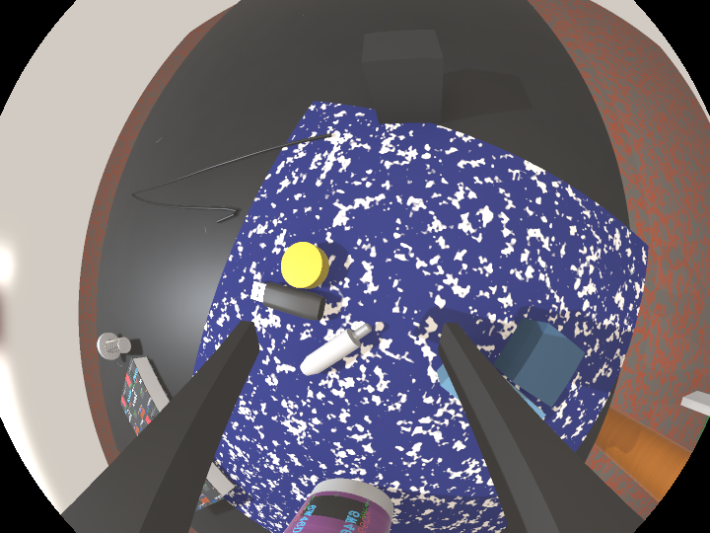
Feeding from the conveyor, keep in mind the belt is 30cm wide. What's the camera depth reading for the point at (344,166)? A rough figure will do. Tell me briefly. Estimated at 15cm.
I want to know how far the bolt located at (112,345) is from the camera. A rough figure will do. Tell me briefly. Maybe 17cm.
